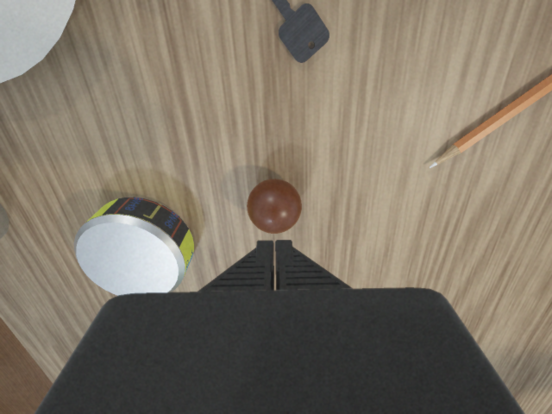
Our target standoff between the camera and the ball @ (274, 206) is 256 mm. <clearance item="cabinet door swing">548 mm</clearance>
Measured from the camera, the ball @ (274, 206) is 192 mm away.
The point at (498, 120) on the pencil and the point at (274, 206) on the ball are 155 mm apart.
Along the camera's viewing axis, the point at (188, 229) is 242 mm out.
